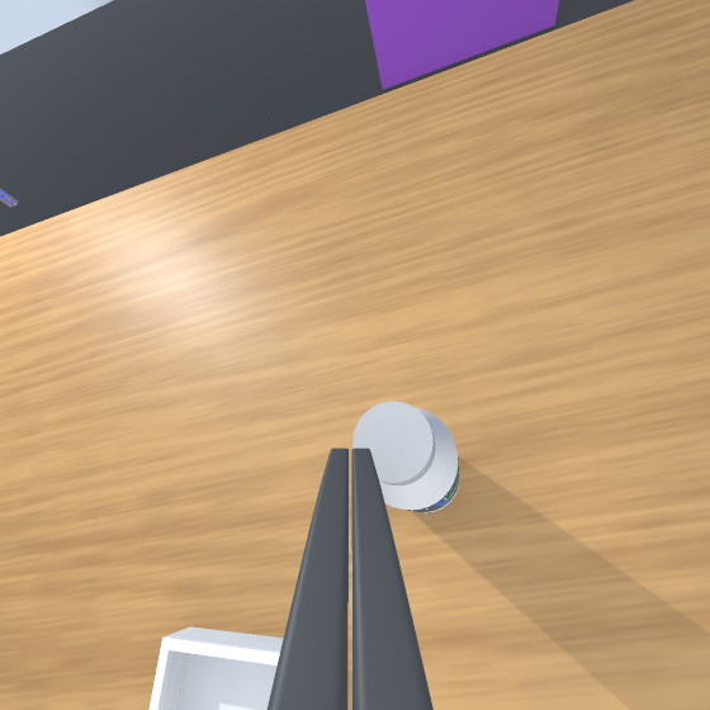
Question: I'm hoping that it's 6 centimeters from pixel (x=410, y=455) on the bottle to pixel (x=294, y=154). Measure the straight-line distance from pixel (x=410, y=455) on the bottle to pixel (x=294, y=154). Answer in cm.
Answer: 37.8 cm

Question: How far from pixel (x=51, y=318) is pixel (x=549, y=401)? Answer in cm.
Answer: 48.3 cm

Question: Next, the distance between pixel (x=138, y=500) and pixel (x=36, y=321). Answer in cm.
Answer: 26 cm

